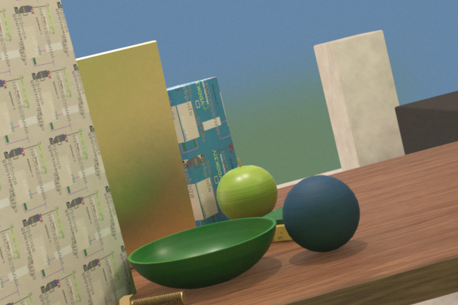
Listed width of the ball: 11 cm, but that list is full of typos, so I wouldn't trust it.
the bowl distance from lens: 81 cm
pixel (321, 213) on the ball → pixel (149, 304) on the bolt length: 17 cm
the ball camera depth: 84 cm
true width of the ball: 7 cm
